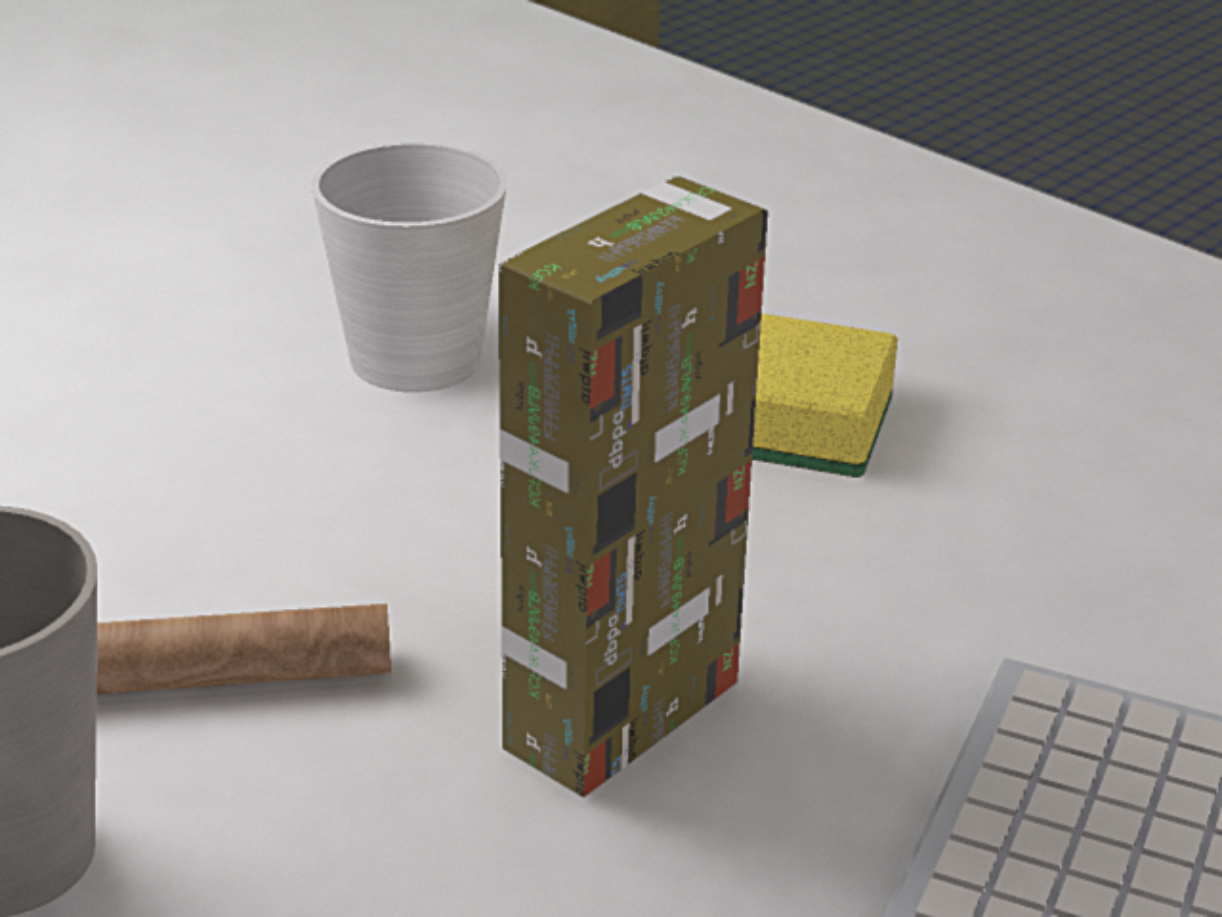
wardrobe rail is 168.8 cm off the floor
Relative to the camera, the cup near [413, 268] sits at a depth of 89.5 cm.
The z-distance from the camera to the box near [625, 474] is 66.5 cm.
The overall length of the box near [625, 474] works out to 19.6 cm.
